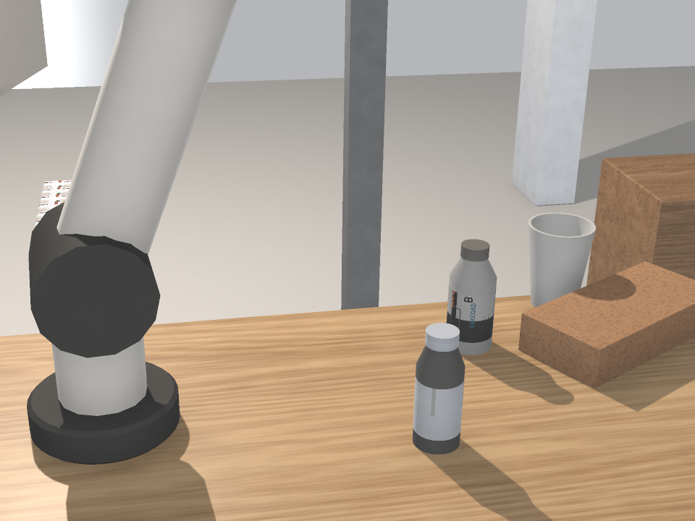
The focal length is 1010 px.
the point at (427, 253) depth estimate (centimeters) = 328.4
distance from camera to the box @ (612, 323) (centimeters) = 106
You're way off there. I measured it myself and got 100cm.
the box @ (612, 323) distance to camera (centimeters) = 100
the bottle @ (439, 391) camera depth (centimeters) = 84.1
